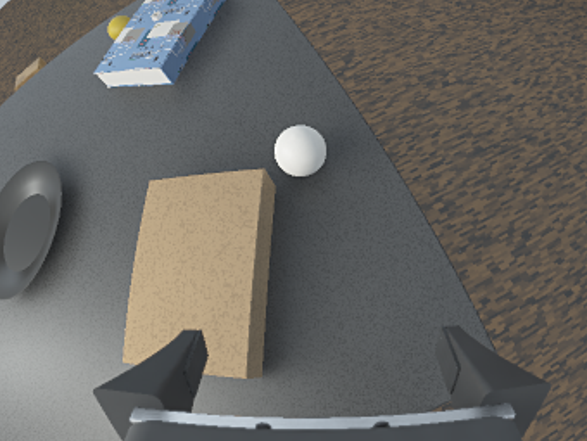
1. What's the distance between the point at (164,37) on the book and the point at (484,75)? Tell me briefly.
About 1133 mm, straight-line.
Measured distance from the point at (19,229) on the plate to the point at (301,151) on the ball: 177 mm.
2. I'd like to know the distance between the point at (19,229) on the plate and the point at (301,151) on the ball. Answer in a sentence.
The answer is 177 mm.
